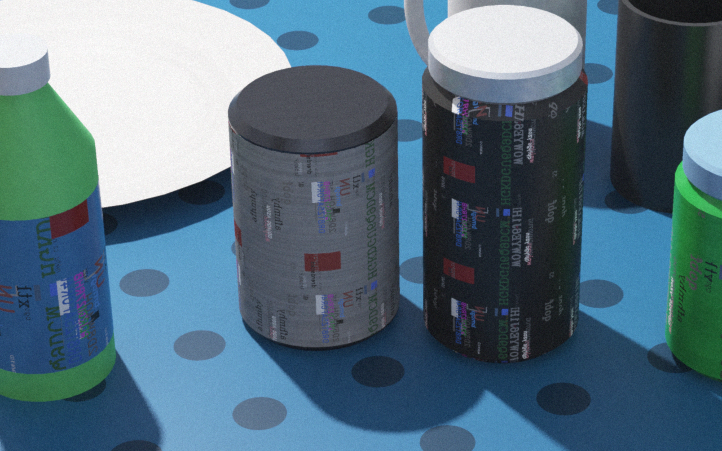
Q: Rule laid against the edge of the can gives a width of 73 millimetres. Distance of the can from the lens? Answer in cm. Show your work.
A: Actual size = 7.3 cm (given)
Opposite edges: (233, 212), (398, 203)
Apparent size = √((398 - 233)² + (212 - 203)²) = 165 px
Focal length ≈ 2240 px
Depth = focal length × actual size / apparent size = 2240 × 7.3 / 165 = 99.1 cm
